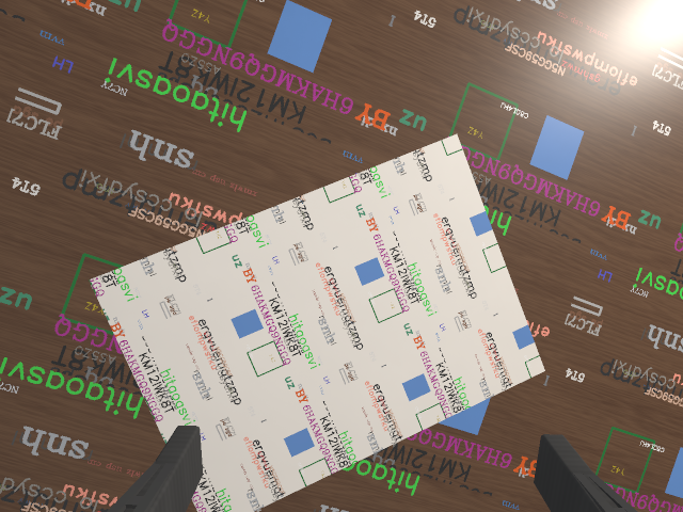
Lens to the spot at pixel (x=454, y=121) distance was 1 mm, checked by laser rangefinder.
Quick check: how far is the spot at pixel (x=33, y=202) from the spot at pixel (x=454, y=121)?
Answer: 314 mm.
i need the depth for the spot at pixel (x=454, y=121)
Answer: That 1 mm doesn't fit this picture. I'd estimate 308 mm.
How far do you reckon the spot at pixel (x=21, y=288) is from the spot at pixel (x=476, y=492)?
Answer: 381 mm.
